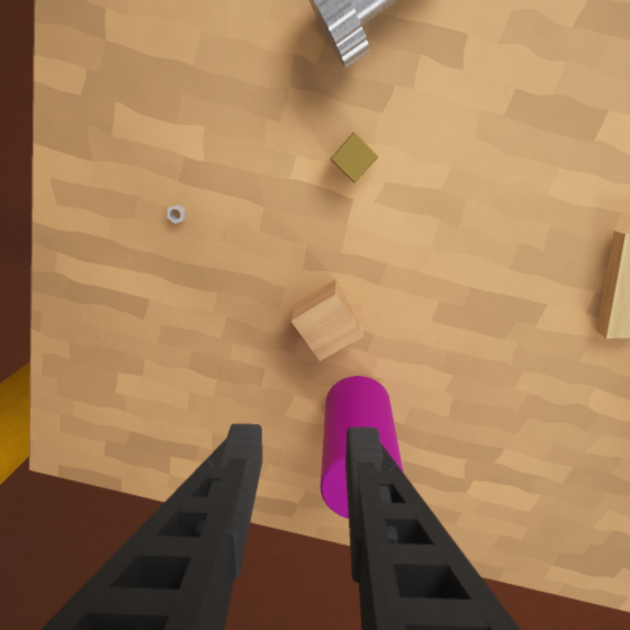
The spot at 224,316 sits 29.3 cm from the camera.
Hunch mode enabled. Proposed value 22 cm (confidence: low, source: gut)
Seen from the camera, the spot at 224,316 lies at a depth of 29.3 cm.
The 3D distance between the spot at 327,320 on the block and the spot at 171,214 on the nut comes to 11.4 cm.
